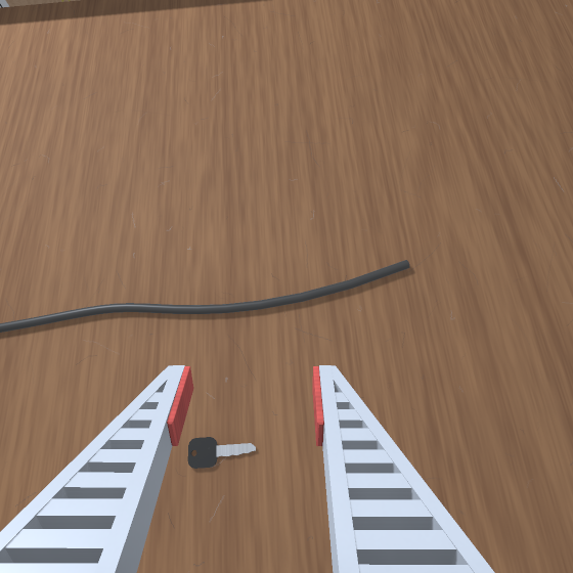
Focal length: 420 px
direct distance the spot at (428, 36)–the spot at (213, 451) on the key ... 42.9 centimeters
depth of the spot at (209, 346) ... 30.3 centimeters
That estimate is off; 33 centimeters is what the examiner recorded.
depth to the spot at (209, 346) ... 33 centimeters
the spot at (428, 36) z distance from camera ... 45.5 centimeters
